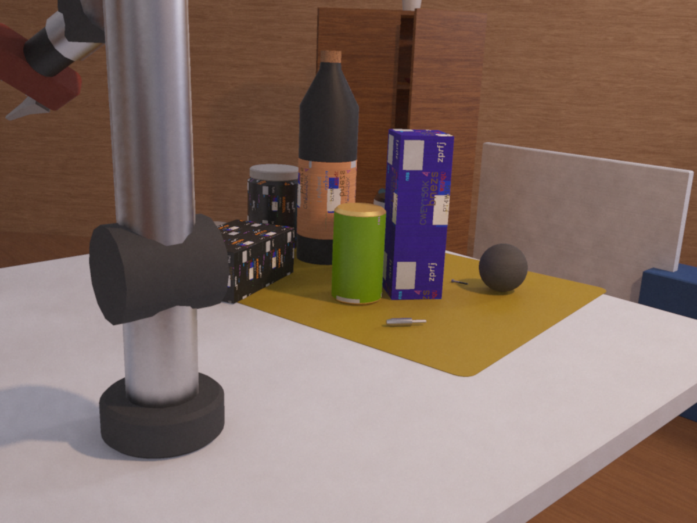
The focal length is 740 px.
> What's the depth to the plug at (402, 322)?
0.878m
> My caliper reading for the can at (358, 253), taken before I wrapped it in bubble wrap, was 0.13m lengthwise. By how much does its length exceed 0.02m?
0.11m
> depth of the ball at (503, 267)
0.992m
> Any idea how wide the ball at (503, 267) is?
0.065m
